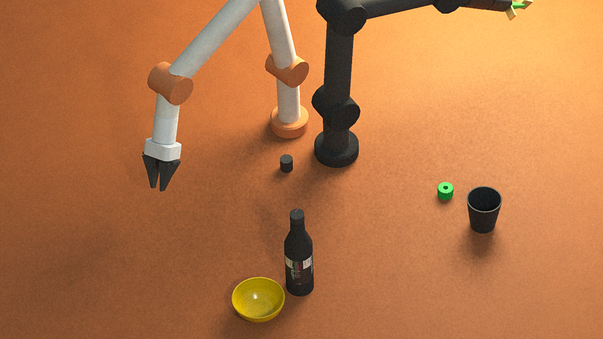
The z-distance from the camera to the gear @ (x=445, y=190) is 3.96 m.
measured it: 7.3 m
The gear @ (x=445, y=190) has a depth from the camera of 7.3 m.
